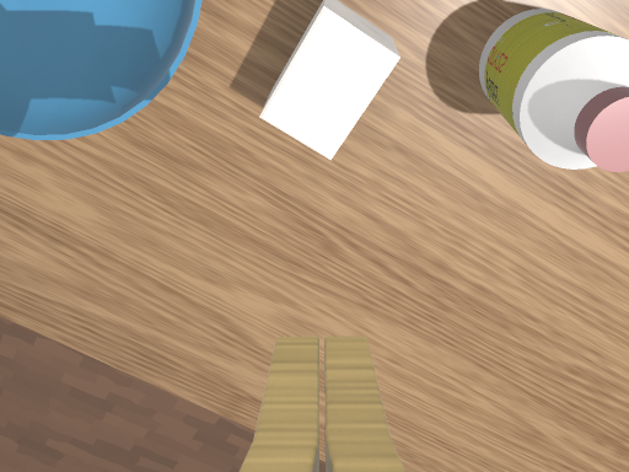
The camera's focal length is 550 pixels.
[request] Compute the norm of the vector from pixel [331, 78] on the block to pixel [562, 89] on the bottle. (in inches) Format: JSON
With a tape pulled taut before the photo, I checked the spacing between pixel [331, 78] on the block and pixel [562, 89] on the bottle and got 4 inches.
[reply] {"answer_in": 4}
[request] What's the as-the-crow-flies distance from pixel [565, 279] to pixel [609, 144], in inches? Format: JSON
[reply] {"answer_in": 8}
